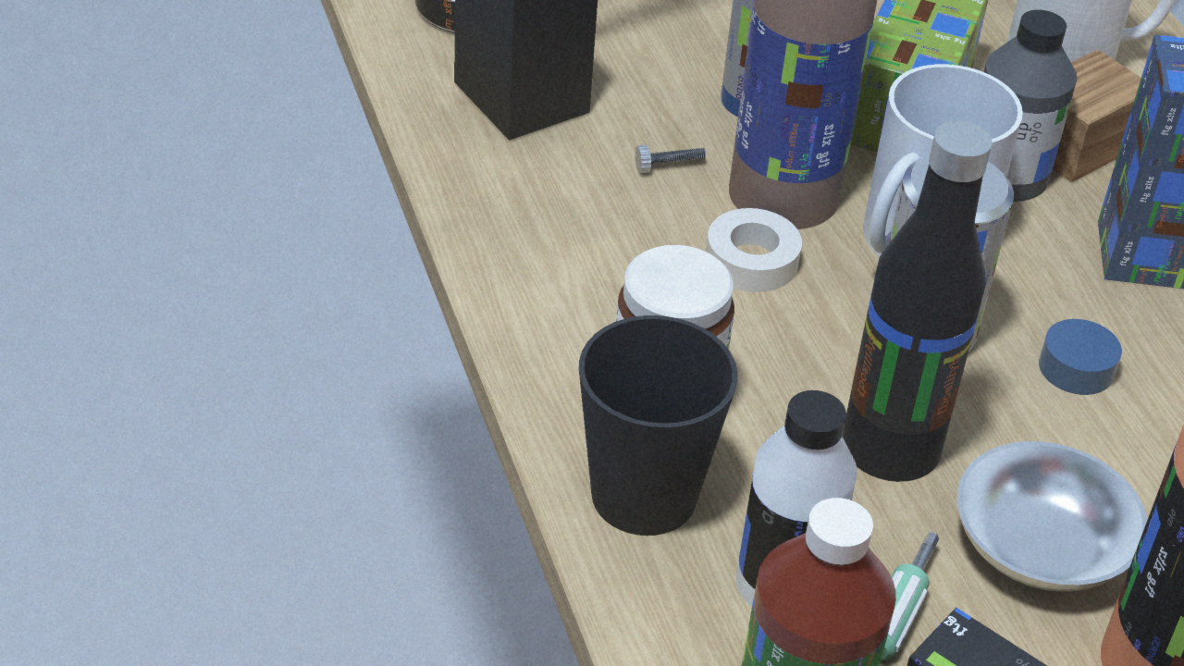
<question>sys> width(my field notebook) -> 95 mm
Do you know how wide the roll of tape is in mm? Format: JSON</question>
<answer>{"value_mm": 60}</answer>
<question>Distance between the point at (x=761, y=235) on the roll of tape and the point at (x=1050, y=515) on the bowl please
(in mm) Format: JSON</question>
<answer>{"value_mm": 278}</answer>
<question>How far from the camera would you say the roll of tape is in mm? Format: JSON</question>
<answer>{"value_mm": 1317}</answer>
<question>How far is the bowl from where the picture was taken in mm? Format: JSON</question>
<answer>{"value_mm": 1159}</answer>
